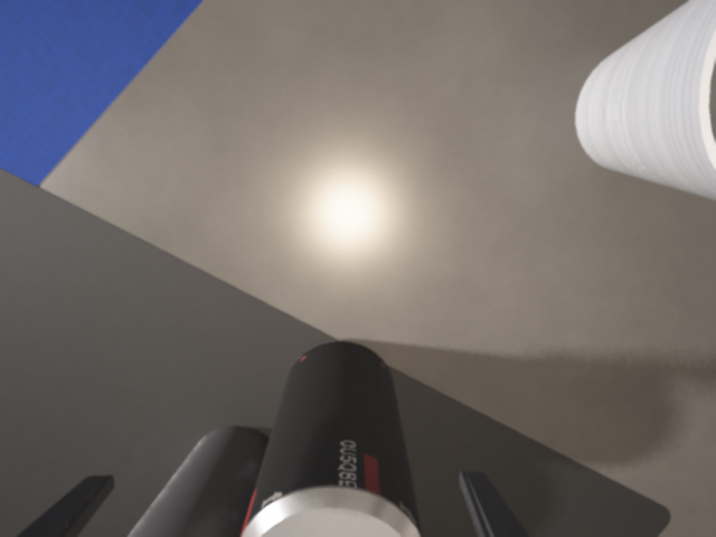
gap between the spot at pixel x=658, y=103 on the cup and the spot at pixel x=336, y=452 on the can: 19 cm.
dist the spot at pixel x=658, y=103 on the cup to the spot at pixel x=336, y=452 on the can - 19 cm
